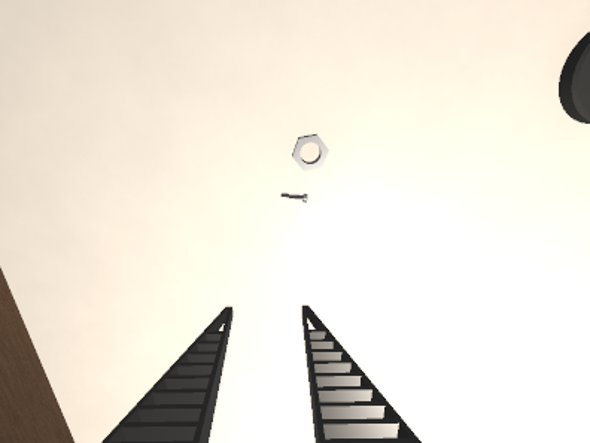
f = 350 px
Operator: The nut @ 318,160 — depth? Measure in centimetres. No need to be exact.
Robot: In camera coordinates, the nut @ 318,160 has a depth of 37 cm.
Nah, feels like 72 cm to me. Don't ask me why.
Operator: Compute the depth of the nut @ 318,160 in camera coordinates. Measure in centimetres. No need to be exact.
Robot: In camera coordinates, the nut @ 318,160 has a depth of 37 cm.
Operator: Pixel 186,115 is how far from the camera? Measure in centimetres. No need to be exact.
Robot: Measured from the camera, pixel 186,115 is 37 cm away.
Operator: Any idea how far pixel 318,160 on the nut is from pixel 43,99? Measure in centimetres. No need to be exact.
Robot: A straight line from pixel 318,160 on the nut to pixel 43,99 would be 28 cm long.
